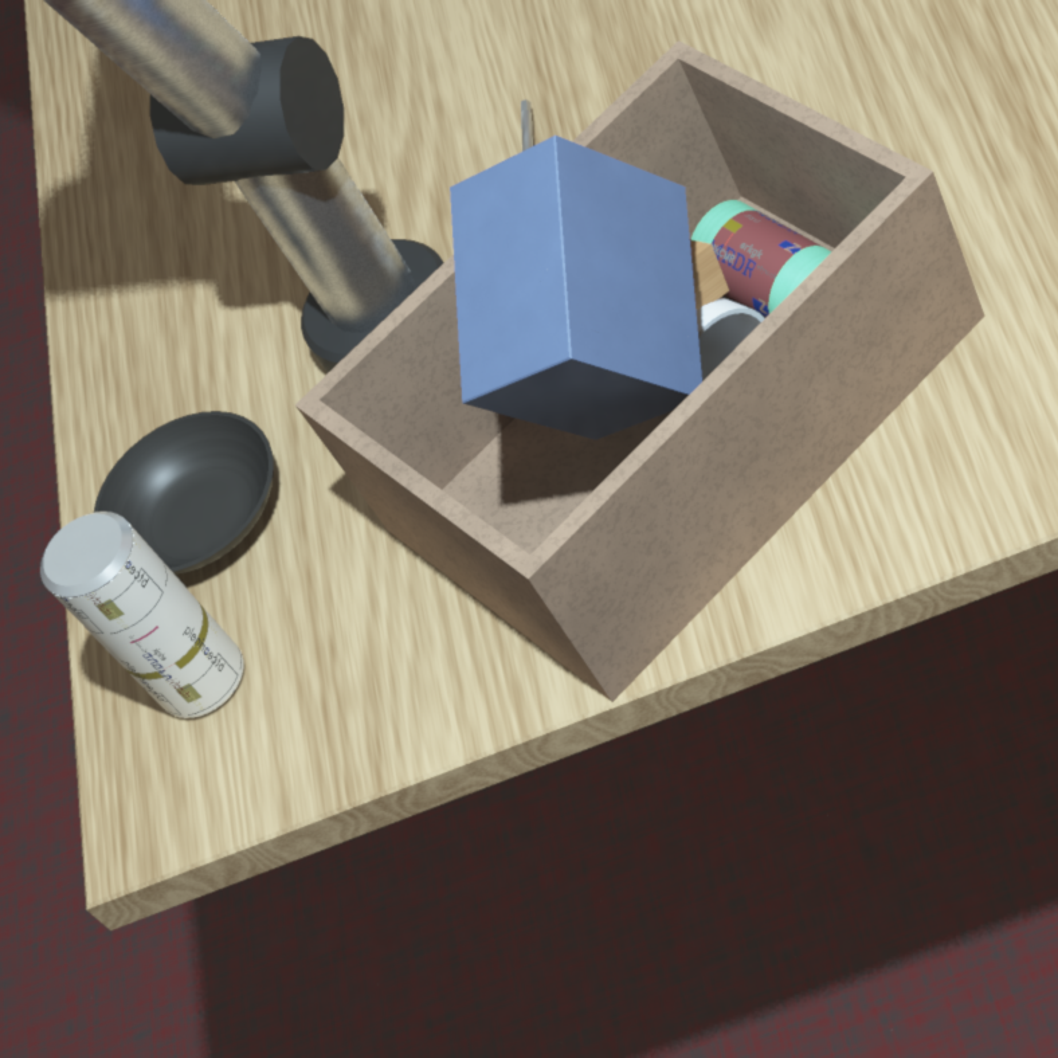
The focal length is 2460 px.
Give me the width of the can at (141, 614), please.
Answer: about 0.05 metres
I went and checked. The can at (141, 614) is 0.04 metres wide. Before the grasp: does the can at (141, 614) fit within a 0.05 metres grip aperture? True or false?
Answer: true
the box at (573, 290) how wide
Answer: about 0.09 metres
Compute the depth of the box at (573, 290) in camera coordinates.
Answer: about 0.94 metres
